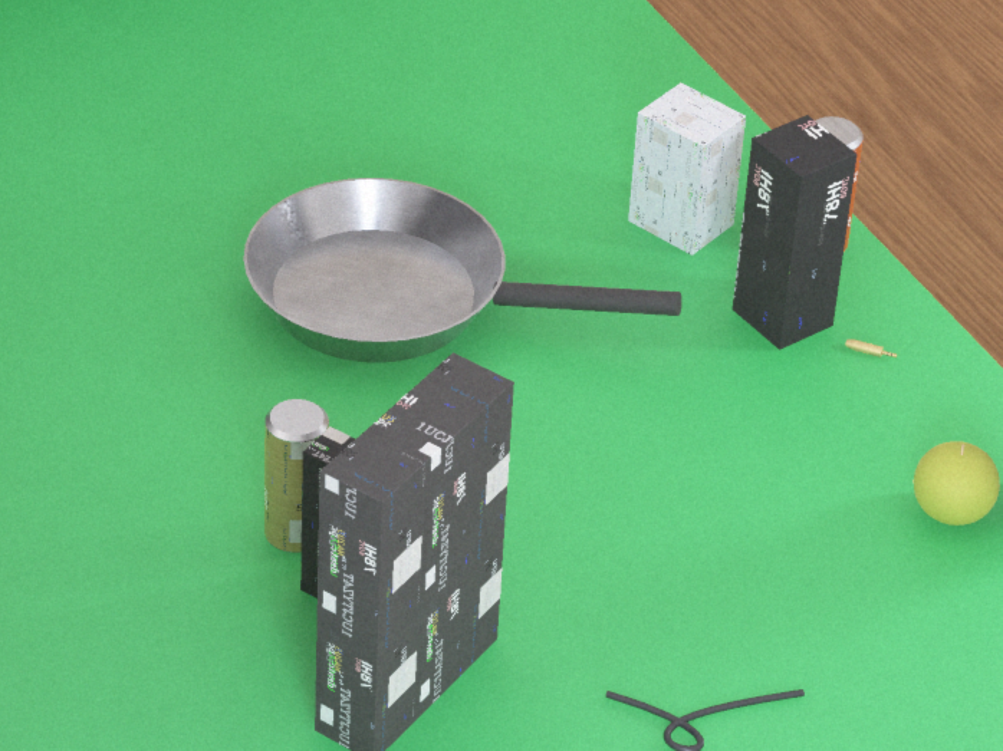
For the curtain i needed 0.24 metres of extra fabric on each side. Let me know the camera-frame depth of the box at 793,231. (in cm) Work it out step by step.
True size ≈ 9.3 cm
Opposite edges: (741, 225), (844, 239)
Size in pixels = √((844 - 741)² + (239 - 225)²) = 104 px
Focal length ≈ 3520 px
Distance = focal length · true size / size in pixels = 3520 · 9.3 / 104 = 314.8 cm
